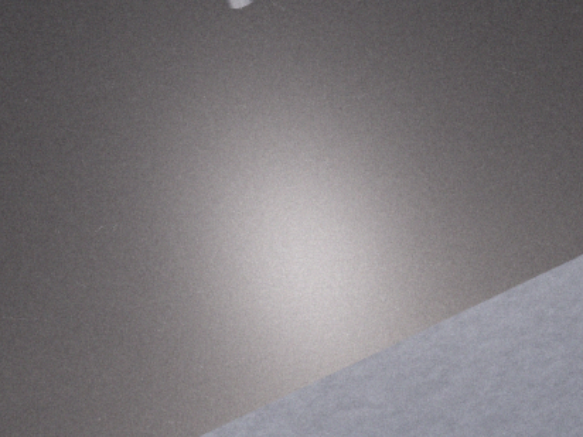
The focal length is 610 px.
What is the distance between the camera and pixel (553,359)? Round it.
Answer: about 2.64 meters
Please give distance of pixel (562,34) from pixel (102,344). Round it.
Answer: about 0.43 meters
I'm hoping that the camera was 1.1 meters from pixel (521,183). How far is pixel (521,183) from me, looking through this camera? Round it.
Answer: about 0.52 meters
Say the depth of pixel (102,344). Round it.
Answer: about 0.52 meters
